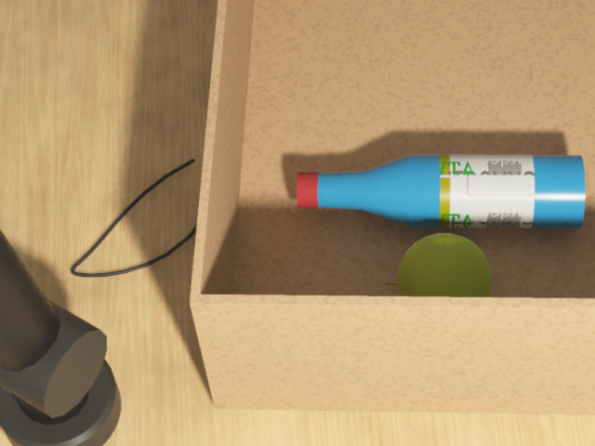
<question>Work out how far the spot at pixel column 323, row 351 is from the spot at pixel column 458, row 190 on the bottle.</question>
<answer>approximately 20 centimeters</answer>
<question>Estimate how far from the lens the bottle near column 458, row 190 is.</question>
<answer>approximately 113.3 centimeters</answer>
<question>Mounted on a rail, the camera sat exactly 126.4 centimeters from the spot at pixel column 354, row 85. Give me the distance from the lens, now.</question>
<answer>126.4 centimeters</answer>
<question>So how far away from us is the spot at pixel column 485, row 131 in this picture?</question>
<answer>approximately 123 centimeters</answer>
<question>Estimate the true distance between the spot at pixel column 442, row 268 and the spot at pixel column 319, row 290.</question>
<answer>approximately 12.6 centimeters</answer>
